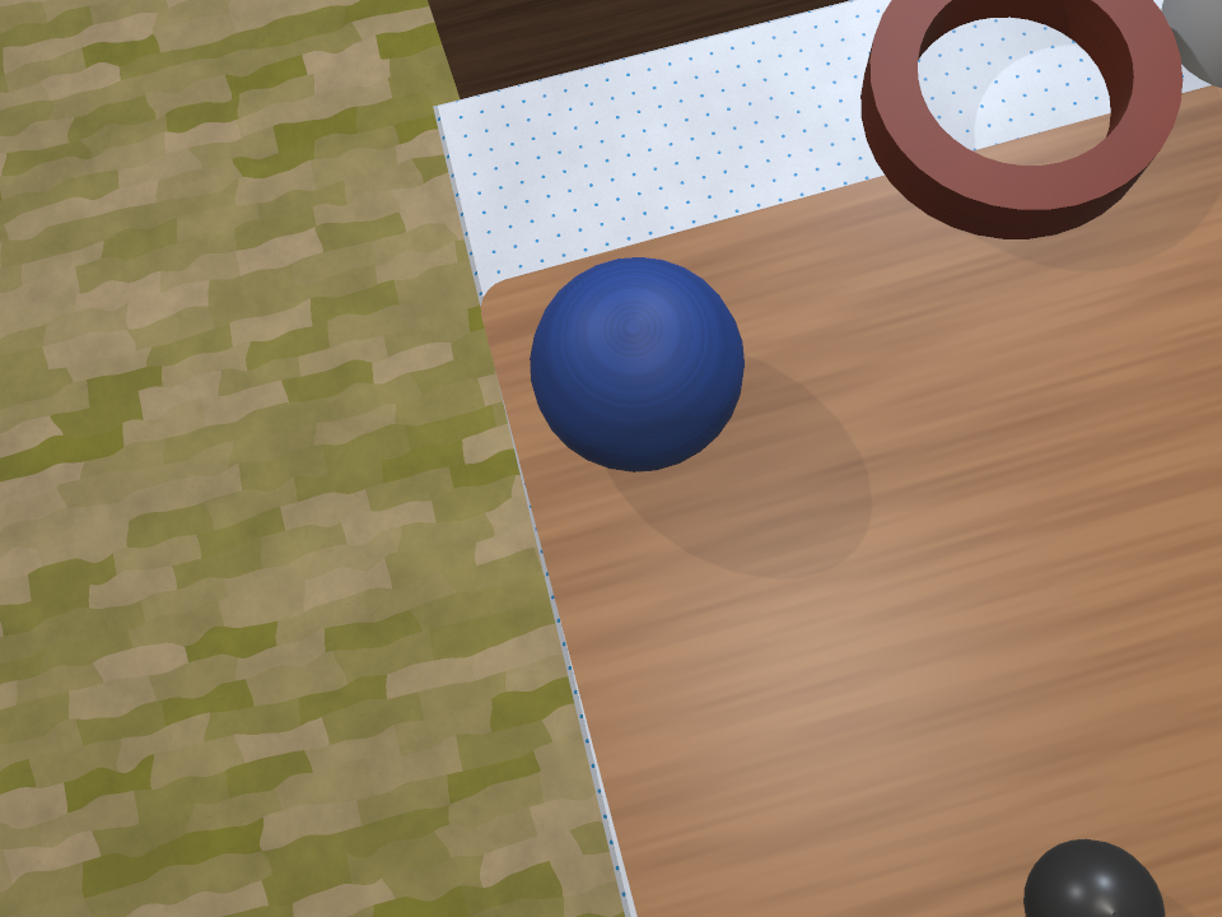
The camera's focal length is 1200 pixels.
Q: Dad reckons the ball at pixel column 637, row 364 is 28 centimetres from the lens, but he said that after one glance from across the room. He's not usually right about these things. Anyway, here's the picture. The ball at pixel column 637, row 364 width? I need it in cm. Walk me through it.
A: Distance from the camera ≈ 38.3 cm
Endpoints: (537, 398), (737, 331)
Size in the image = √((737 − 537)² + (398 − 331)²) = 211 px
True size = distance from the camera × size in the image / focal length = 38.3 × 211 / 1200 = 6.7 cm
